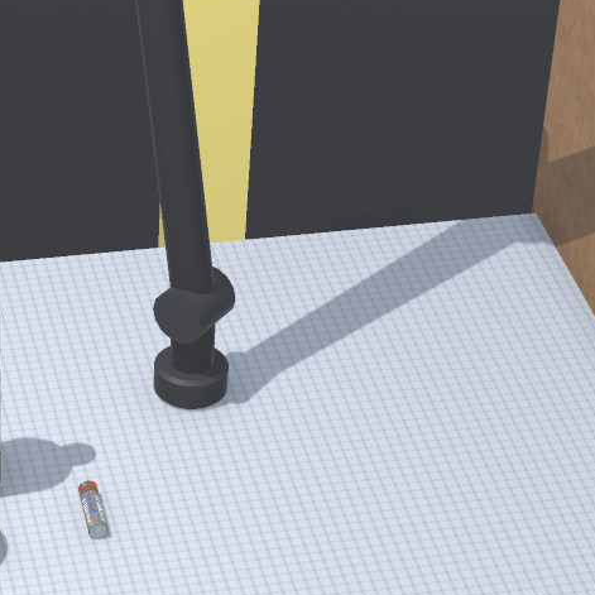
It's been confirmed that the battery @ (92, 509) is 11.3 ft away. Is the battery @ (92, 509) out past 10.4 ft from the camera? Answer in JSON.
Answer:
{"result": true}
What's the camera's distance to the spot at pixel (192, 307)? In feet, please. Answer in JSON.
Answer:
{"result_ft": 11.7}
